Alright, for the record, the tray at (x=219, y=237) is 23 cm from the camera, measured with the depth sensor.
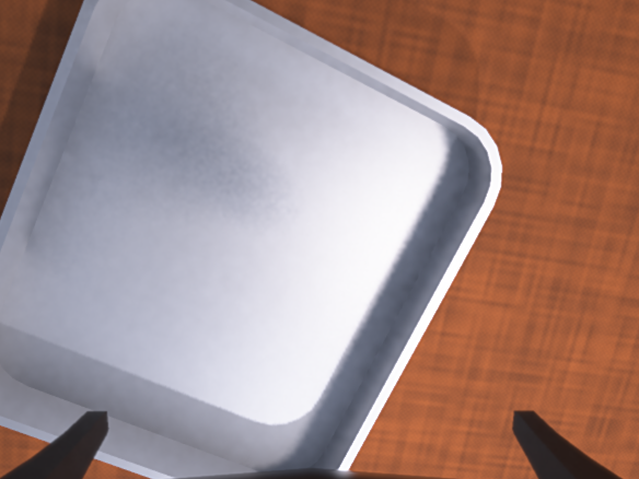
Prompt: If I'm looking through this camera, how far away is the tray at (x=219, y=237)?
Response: 23 cm.

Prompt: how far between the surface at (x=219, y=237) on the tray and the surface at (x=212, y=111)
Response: 5.6 cm.

